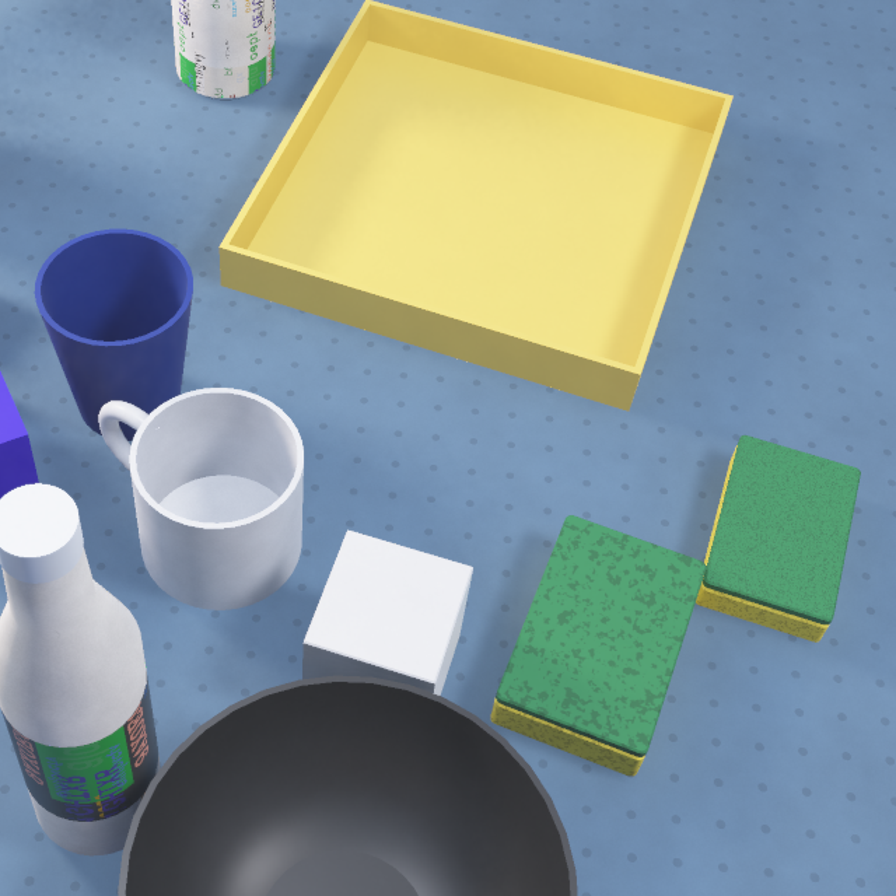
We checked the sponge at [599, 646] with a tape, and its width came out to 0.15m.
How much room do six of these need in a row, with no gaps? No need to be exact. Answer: 0.9m
